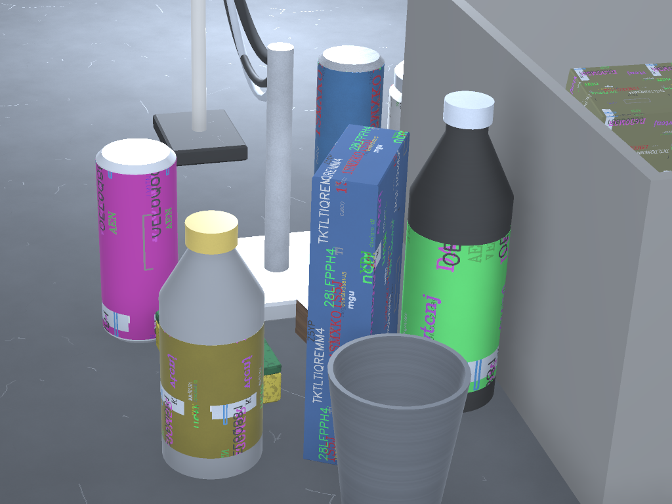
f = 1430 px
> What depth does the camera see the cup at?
76 cm.
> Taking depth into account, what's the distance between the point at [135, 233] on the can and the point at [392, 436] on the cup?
26.8 cm.
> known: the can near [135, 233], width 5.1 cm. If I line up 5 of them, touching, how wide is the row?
25.5 cm.
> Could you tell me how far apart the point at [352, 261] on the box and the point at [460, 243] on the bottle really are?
9.1 cm.
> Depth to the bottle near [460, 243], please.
84.9 cm.
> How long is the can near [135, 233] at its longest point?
13.7 cm.
